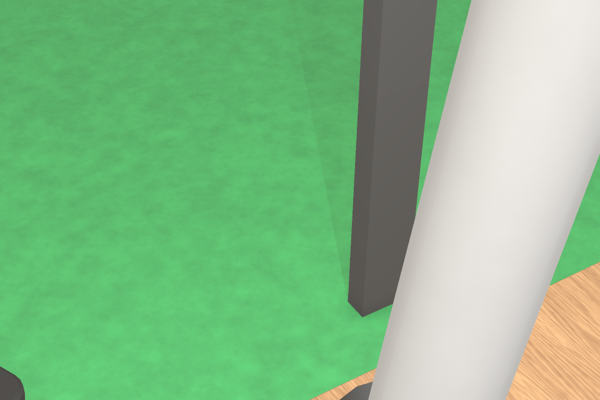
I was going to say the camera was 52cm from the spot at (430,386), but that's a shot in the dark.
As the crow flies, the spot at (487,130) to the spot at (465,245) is 6.9cm.
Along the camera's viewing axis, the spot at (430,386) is 58.5cm out.
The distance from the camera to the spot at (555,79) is 45.5cm.
